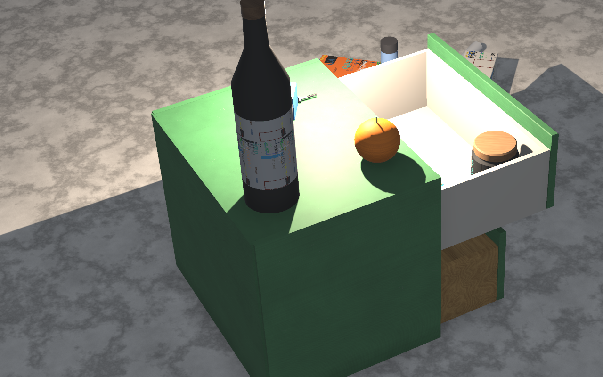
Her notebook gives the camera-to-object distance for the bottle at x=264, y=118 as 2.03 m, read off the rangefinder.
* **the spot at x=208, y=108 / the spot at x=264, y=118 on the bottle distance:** 0.42 m
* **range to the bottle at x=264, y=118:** 2.03 m
